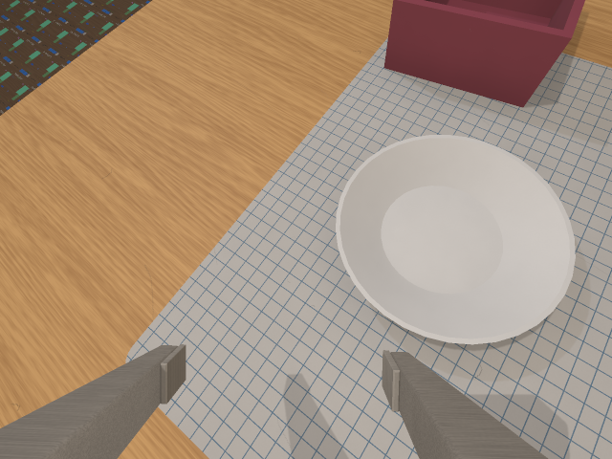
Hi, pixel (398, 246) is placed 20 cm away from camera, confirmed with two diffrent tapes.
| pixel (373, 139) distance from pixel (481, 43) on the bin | 9 cm |
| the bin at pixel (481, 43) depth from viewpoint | 21 cm |
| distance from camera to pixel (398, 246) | 20 cm |
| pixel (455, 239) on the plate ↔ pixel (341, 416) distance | 12 cm |
